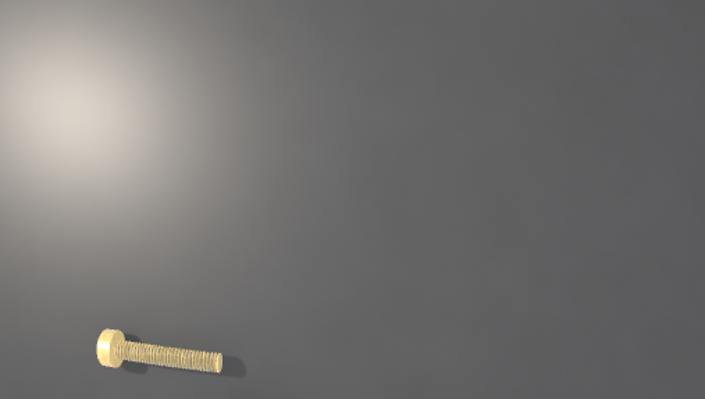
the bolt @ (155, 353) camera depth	10.7 in
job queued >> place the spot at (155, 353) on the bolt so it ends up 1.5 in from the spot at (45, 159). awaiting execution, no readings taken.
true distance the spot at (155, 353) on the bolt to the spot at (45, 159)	5.8 in
